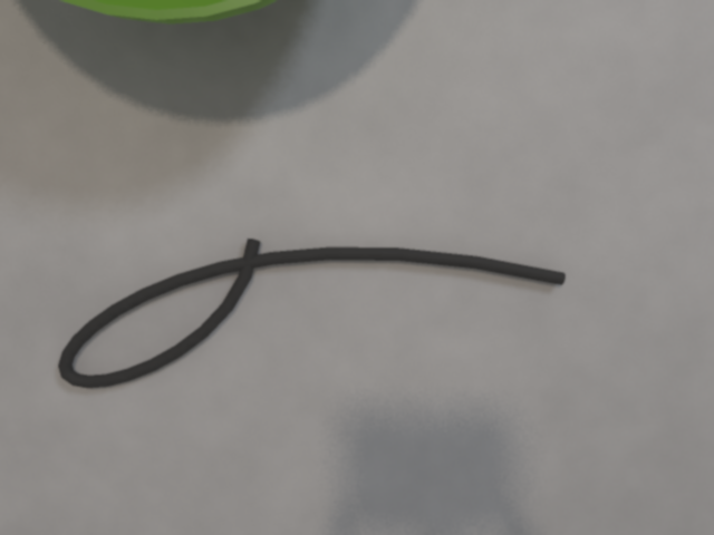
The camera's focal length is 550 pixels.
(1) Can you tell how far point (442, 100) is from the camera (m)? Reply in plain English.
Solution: The range from the camera to point (442, 100) is 0.249 m.
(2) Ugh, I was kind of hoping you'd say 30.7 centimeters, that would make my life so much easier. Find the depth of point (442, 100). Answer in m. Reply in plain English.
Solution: Point (442, 100) is at a depth of 0.249 m.
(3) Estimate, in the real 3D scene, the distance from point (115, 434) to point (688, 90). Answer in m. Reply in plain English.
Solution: Measured point to point, point (115, 434) and point (688, 90) are 0.32 m apart.
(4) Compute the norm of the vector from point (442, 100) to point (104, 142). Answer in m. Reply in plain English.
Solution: Measured point to point, point (442, 100) and point (104, 142) are 0.155 m apart.
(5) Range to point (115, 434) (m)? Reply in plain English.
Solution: The range from the camera to point (115, 434) is 0.278 m.
